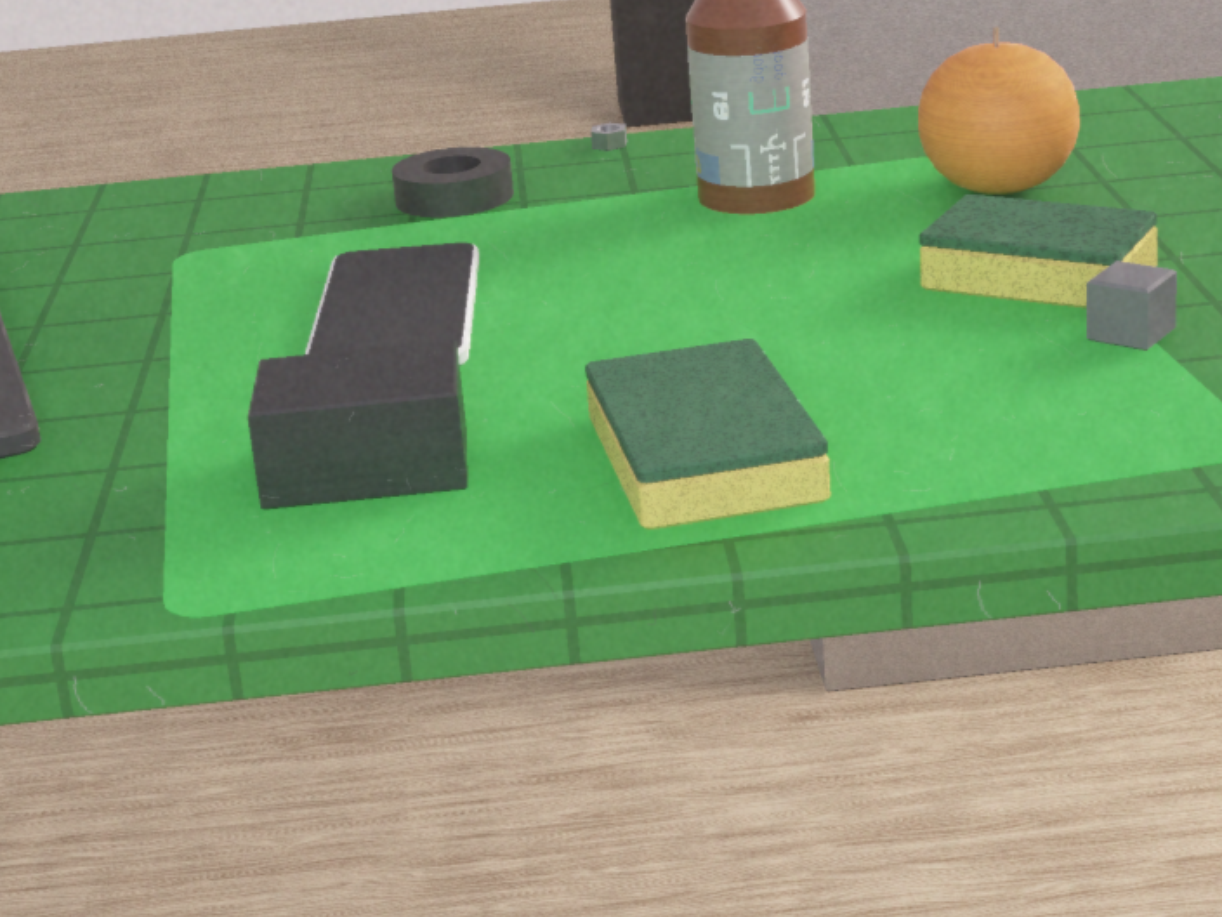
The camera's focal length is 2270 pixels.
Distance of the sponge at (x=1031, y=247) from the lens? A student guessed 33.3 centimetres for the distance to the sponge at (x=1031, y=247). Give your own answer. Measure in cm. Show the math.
True size ≈ 10.5 cm
Edges: (920, 241), (1155, 262)
Size in pixels = √((1155 - 920)² + (262 - 241)²) = 236 px
Depth = focal length · true size / size in pixels = 2270 · 10.5 / 236 = 101.0 cm
